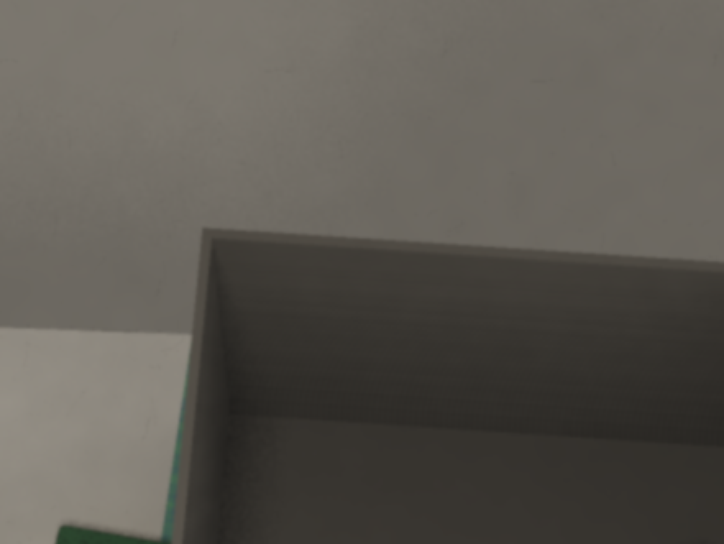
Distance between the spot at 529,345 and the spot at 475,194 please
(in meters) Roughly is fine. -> 0.9 m
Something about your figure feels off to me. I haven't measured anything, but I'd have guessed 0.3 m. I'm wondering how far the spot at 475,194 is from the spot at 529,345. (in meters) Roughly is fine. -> 0.9 m
